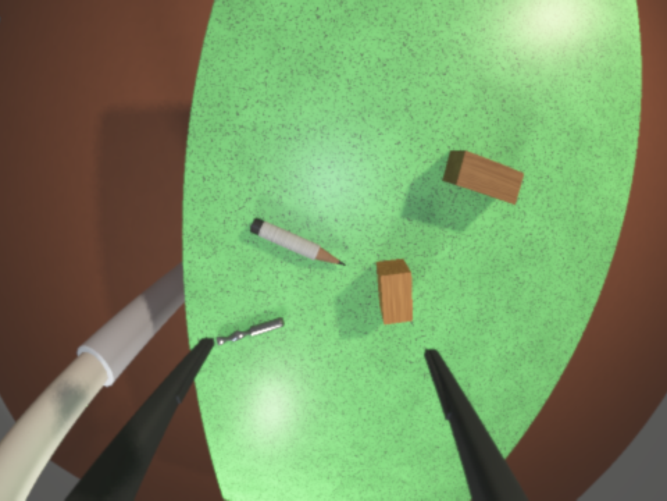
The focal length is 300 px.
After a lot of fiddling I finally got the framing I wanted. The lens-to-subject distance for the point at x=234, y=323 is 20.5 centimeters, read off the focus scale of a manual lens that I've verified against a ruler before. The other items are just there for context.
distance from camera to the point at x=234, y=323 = 20.5 centimeters.
